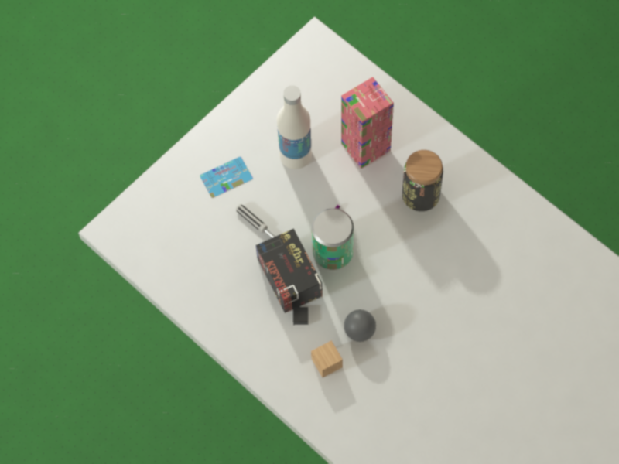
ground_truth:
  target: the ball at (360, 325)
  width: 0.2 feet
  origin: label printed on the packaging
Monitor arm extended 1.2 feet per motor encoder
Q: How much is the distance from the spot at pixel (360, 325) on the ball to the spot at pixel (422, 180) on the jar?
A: approximately 1 foot
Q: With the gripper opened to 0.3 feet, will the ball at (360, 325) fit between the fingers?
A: yes
